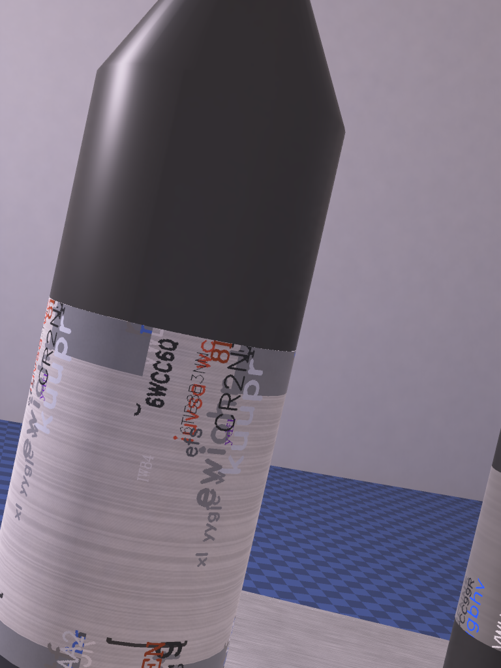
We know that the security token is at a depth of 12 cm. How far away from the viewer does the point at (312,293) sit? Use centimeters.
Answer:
286 cm
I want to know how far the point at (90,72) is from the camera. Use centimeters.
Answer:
262 cm
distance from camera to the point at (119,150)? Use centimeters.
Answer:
27 cm
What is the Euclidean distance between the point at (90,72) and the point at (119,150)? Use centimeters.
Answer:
250 cm
